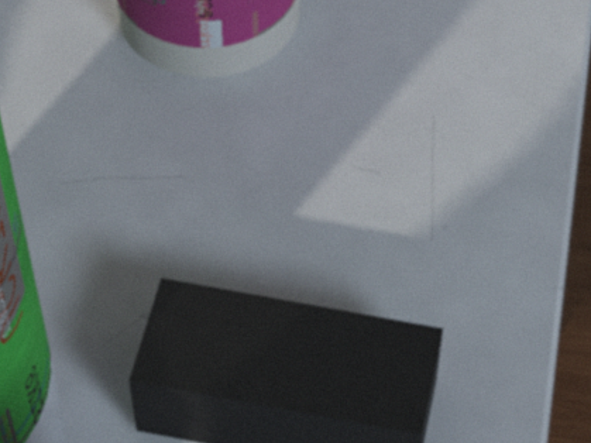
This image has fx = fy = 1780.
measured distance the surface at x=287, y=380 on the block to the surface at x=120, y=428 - 5.8 centimeters
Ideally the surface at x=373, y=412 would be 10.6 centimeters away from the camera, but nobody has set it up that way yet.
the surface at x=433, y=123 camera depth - 60.8 centimeters
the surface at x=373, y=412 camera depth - 50.6 centimeters
